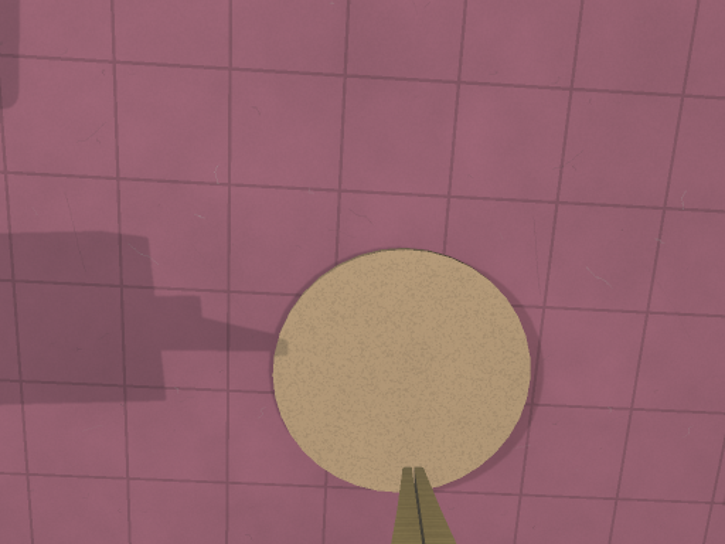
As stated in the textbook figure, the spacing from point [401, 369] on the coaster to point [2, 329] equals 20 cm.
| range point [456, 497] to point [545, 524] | 5.2 cm. |
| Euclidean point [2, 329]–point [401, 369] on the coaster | 20 cm. |
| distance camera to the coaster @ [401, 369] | 29.5 cm. |
